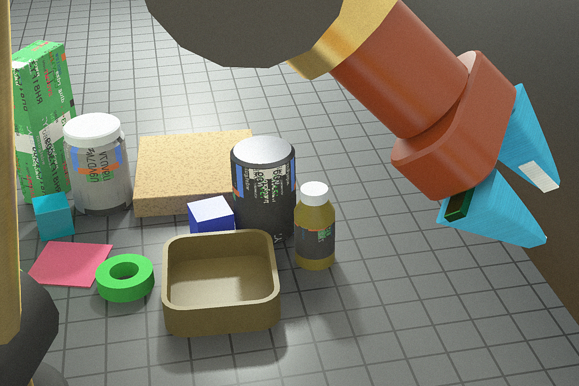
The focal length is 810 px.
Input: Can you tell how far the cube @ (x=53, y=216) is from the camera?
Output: around 95.7 cm
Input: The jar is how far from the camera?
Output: around 96.6 cm
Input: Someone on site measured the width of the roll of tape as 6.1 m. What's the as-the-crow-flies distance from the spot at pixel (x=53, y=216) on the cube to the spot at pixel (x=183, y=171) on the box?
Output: around 17.7 cm
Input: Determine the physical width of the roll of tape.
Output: 6.1 m can't be right. It looks like about 6.1 cm.
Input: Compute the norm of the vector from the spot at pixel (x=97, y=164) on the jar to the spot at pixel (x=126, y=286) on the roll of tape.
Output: around 17.7 cm
